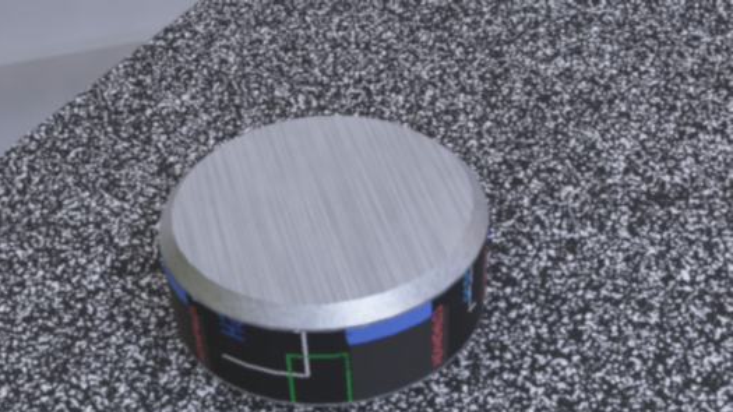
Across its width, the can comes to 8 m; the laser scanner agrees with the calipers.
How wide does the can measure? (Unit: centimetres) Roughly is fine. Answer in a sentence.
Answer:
That 8 m doesn't fit this picture. I'd estimate 8 centimeters.
